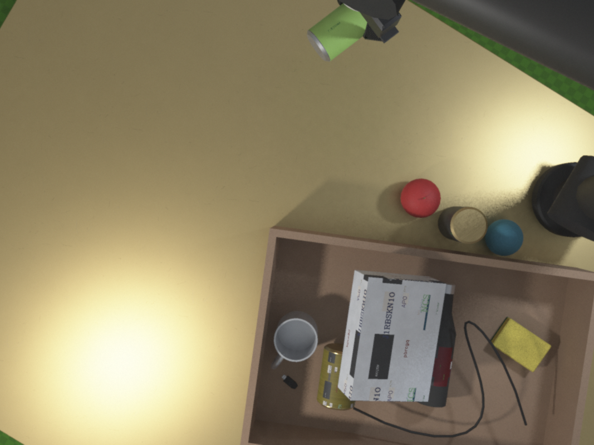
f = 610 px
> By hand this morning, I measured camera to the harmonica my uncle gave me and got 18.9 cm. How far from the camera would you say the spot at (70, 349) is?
The camera is 122.3 cm from the spot at (70, 349).
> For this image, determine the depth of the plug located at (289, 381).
The depth is 120.3 cm.
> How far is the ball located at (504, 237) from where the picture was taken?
Roughly 111.9 cm from the viewpoint.
